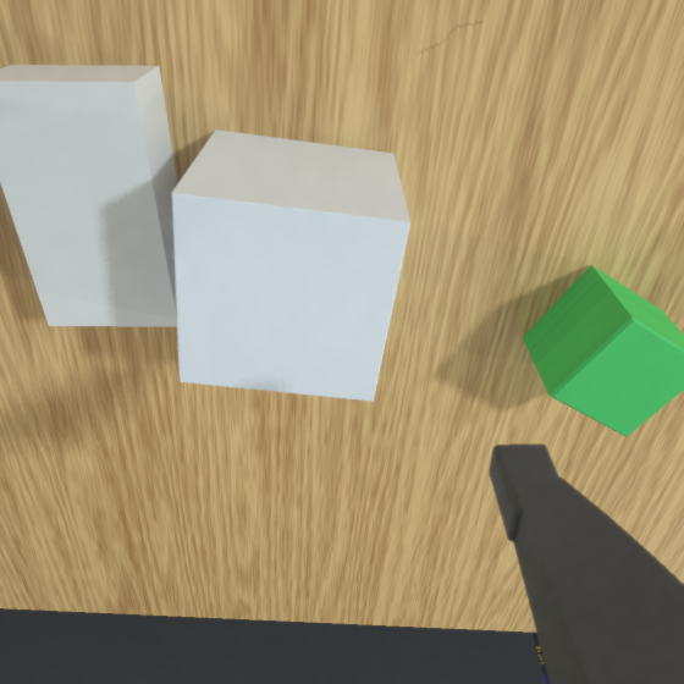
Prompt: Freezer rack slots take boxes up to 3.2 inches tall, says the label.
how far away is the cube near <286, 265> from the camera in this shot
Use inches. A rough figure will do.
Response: 6

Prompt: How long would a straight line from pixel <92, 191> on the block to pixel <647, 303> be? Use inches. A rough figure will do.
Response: 8

